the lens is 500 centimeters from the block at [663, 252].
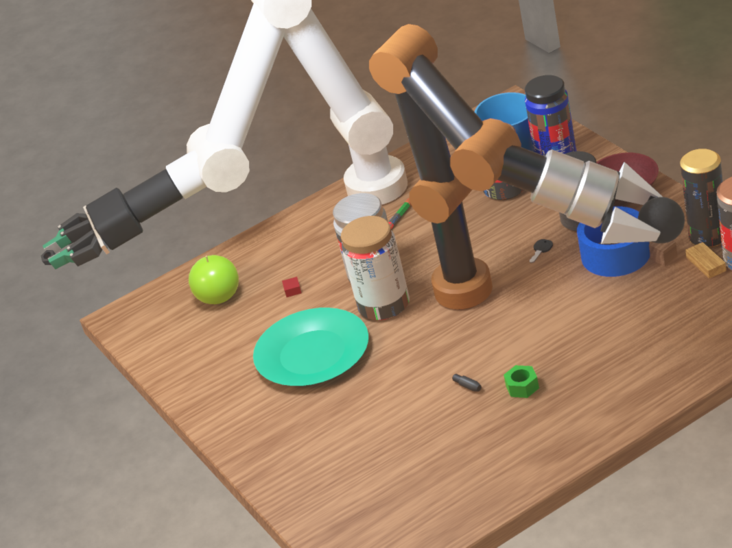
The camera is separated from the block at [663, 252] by 500 centimeters.
